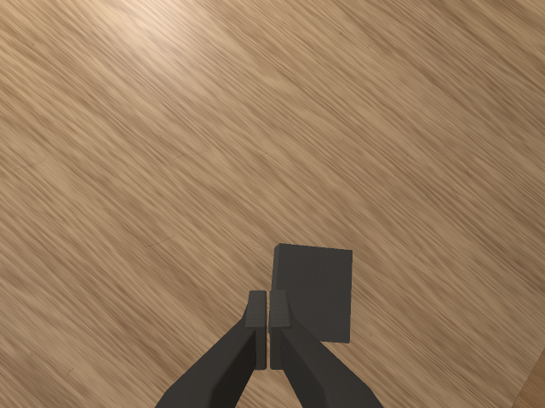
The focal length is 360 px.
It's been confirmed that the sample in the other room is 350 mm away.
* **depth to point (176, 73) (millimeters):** 323
